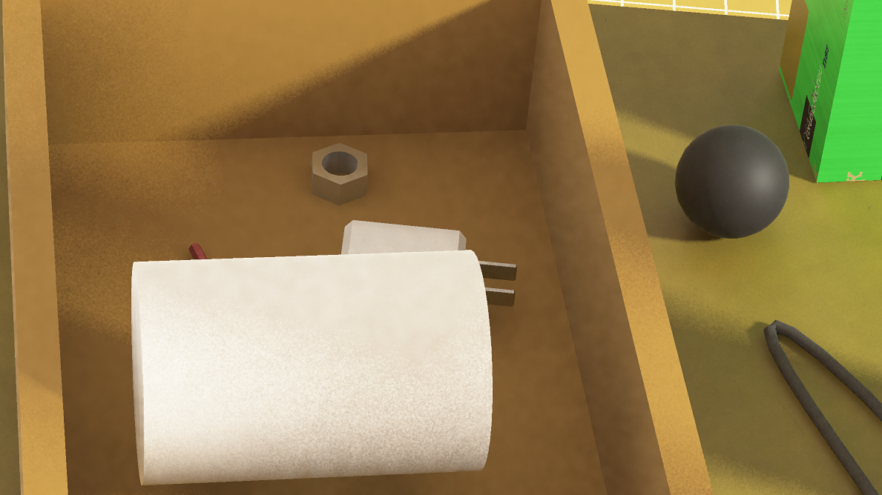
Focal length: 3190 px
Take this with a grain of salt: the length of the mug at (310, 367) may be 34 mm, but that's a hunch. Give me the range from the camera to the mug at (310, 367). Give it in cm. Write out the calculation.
Actual size ≈ 10.7 cm
Edge pixels: (133, 373), (491, 360)
Apparent size = √((491 − 133)² + (373 − 360)²) = 358 px
Depth = focal length × actual size / apparent size = 3190 × 10.7 / 358 = 95.3 cm
